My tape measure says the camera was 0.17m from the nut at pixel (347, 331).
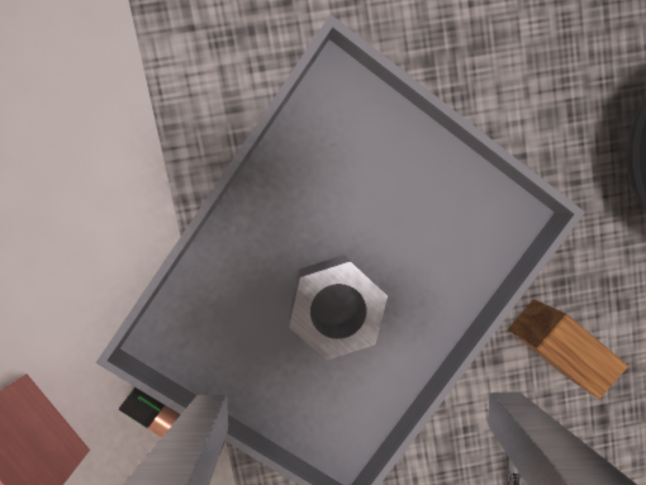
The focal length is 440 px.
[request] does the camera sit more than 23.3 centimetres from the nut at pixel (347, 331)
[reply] No.
